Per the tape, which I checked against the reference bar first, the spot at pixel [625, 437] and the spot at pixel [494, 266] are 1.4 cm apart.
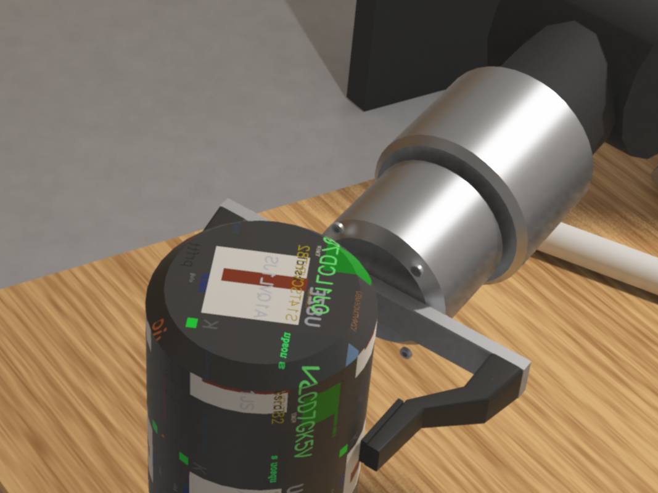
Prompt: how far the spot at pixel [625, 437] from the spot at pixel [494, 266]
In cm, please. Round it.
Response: That 1.4 cm doesn't fit this picture. I'd estimate 53 cm.

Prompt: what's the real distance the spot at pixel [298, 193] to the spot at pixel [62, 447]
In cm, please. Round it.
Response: About 184 cm

